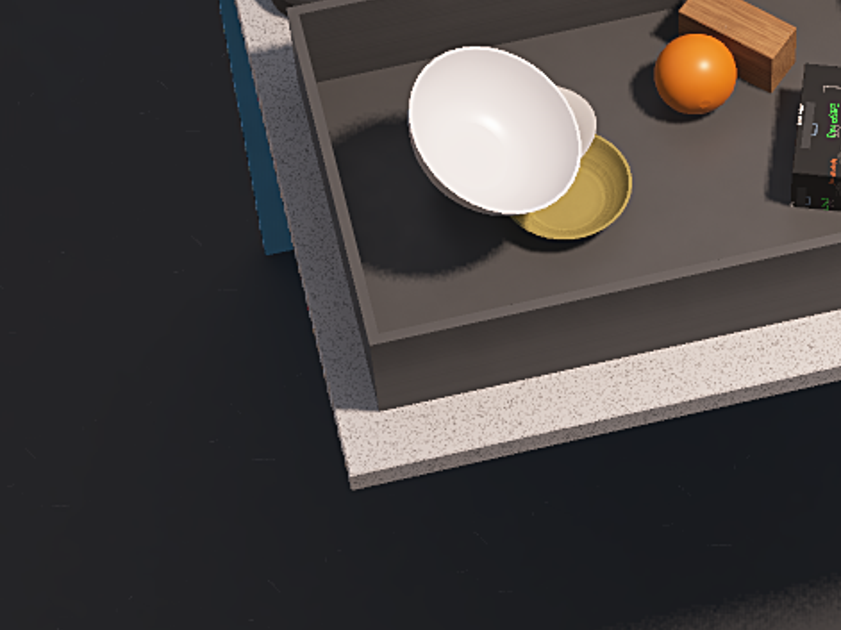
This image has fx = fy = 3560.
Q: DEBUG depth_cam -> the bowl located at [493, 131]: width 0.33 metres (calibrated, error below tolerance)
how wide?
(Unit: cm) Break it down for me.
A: Actual span = 33.0 cm (as stated)
No estimate is needed, so the answer is 33.0 cm.
